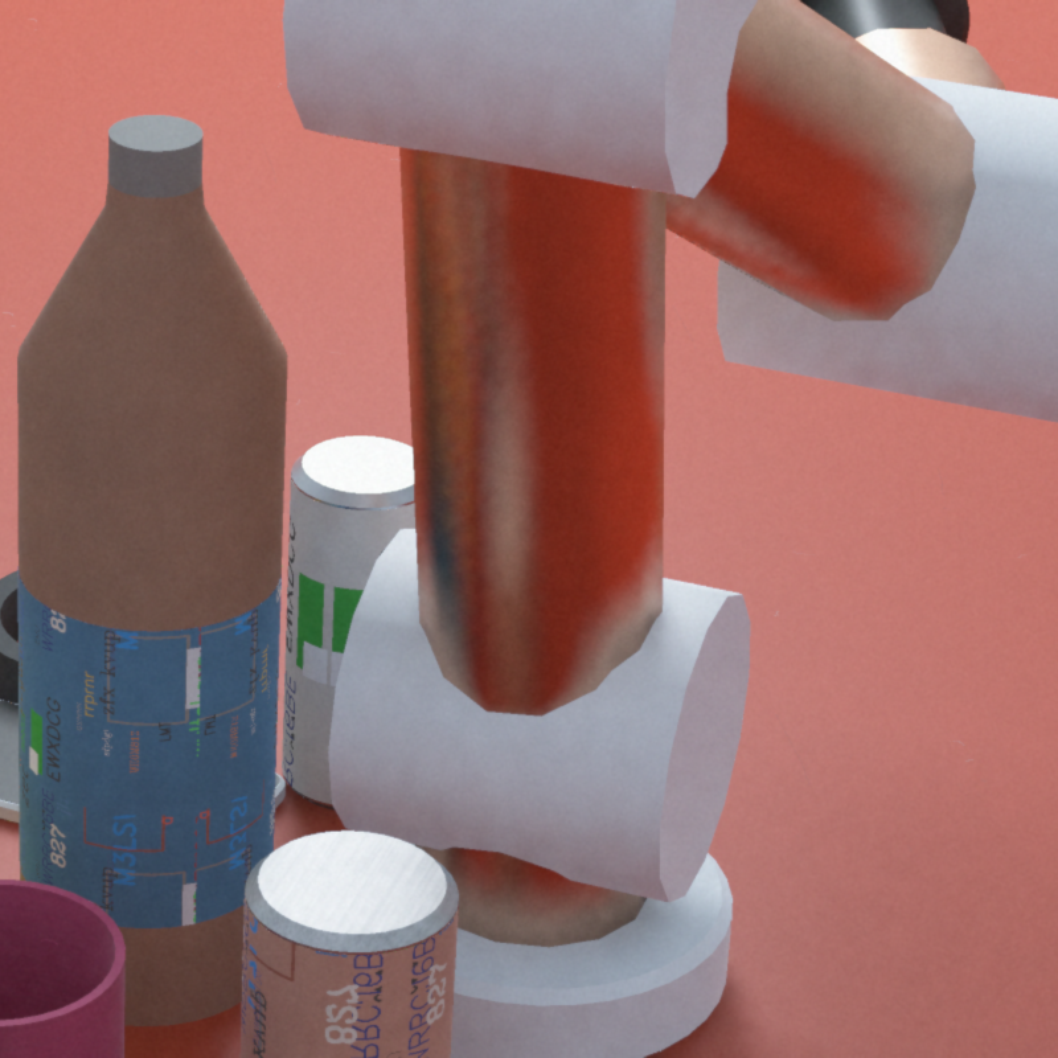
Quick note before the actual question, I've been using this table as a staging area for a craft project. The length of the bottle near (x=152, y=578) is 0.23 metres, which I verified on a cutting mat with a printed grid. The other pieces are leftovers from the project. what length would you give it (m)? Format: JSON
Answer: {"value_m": 0.23}
